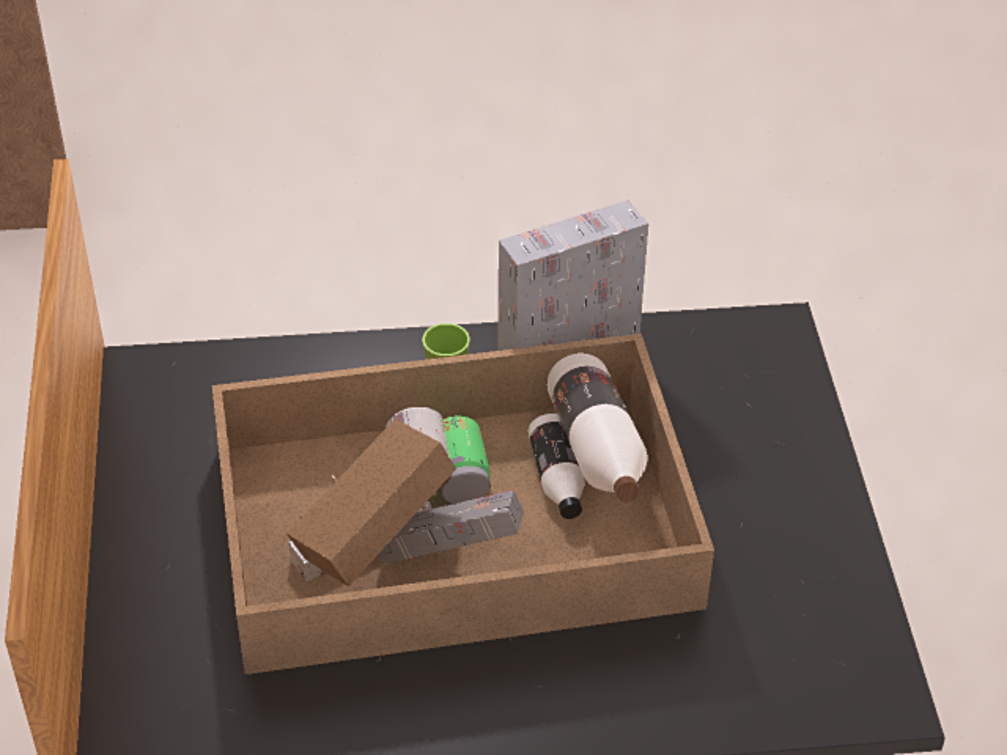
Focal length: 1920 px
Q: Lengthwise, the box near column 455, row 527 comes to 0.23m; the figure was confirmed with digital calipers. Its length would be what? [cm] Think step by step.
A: Real size = 23.0 cm (your figure)
So the length is 23.0 cm.
